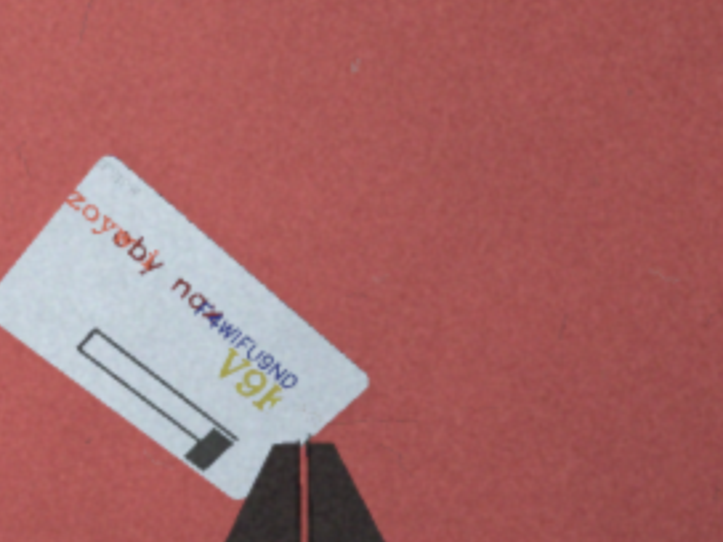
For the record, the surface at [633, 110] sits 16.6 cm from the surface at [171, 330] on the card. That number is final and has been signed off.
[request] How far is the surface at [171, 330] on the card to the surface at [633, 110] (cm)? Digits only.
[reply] 16.6
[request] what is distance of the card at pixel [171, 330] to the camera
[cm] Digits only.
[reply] 27.1
